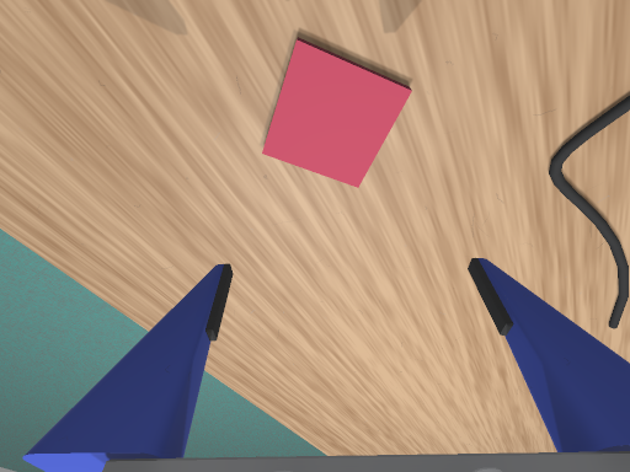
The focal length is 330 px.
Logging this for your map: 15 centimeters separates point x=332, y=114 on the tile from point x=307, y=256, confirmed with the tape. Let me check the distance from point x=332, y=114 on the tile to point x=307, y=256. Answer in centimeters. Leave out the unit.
15
